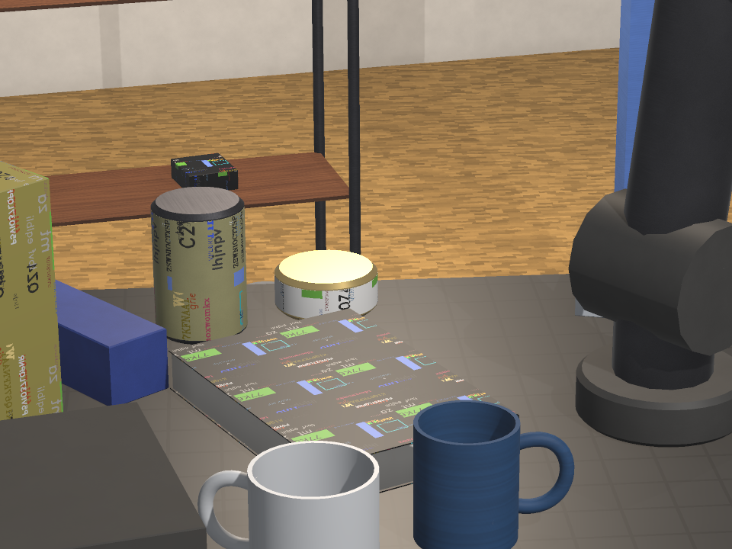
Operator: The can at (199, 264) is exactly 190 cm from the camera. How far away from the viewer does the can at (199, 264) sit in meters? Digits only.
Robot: 1.9
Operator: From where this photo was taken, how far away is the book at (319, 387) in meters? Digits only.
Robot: 1.76
